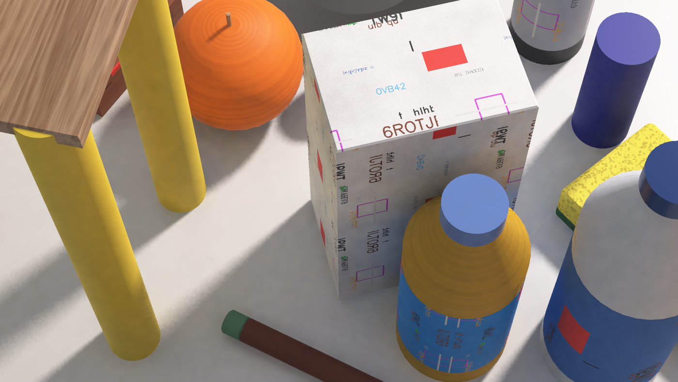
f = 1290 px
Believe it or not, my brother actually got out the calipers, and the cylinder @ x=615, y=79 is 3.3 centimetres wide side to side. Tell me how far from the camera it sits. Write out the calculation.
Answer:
Actual size: about 3.3 cm (given)
Edges: (585, 71), (643, 89)
Apparent size = sqrt((643 - 585)^2 + (89 - 71)^2) = 61 px
Depth = focal length * actual size / apparent size = 1290 * 3.3 / 61 = 69.8 cm
